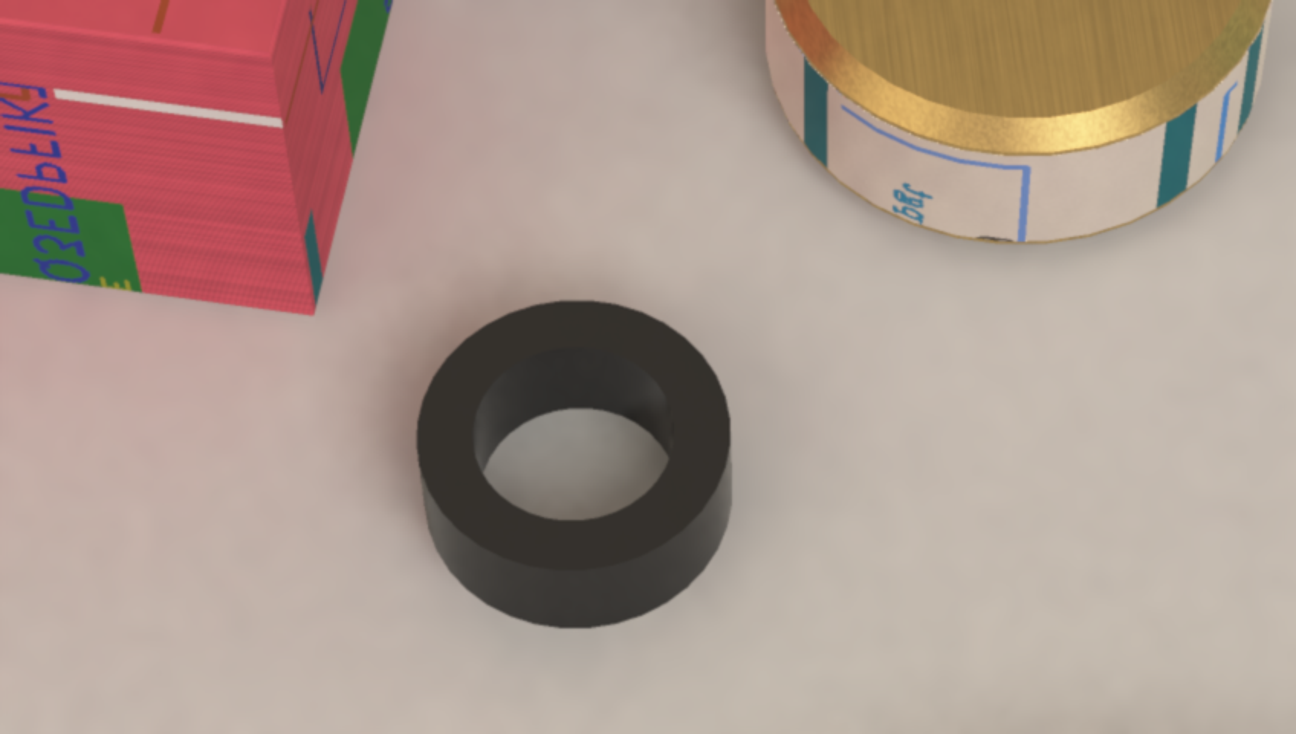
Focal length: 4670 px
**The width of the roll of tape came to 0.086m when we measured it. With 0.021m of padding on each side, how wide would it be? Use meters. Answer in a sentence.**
That comes to 0.128m.

